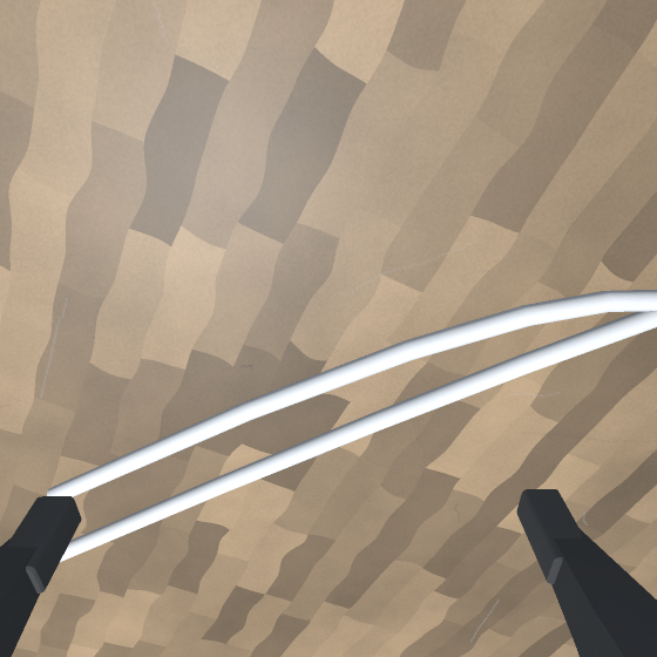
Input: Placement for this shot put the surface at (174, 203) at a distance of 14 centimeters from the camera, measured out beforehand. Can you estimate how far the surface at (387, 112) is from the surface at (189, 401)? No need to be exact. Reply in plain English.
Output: The segment joining the surface at (189, 401) and the surface at (387, 112) has a length of 12 centimeters.
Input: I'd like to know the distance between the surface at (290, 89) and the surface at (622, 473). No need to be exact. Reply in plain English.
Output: Going straight from the surface at (290, 89) to the surface at (622, 473) covers 19 centimeters.
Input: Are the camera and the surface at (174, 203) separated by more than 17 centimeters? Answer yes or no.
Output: No
